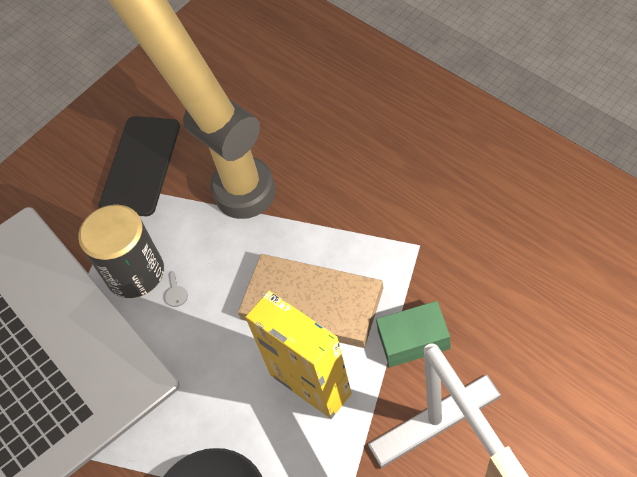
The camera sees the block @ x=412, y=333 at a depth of 114.7cm.
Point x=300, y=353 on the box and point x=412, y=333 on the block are 18.5cm apart.
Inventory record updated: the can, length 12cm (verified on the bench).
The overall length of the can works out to 12cm.
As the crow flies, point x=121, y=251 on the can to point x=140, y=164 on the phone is 21.2cm.
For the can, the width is 7cm.
